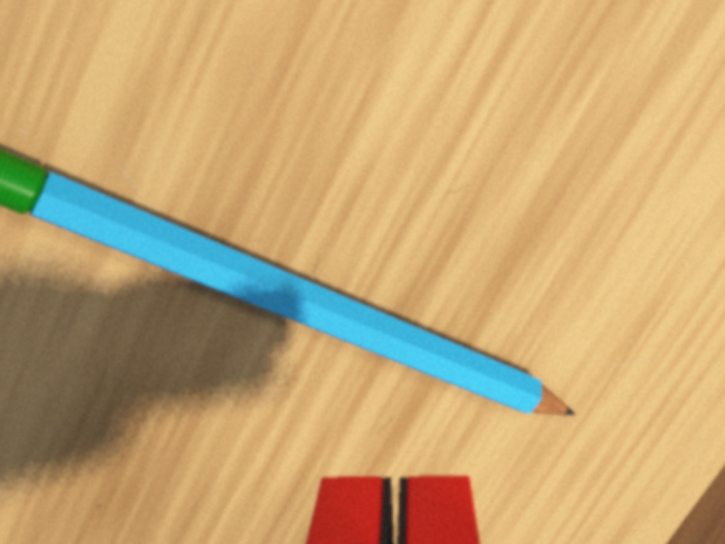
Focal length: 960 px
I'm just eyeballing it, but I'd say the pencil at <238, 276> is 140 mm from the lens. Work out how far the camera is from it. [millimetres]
164 mm
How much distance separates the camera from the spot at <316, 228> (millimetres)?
171 mm
